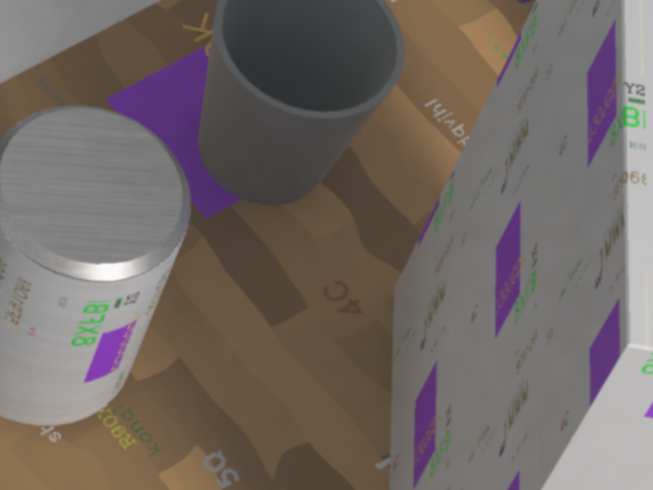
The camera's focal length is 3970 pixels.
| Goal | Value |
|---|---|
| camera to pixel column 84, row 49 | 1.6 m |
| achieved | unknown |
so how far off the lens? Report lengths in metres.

That's 1.57 m.

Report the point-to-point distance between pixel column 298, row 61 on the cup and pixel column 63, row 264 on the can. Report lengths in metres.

~0.21 m

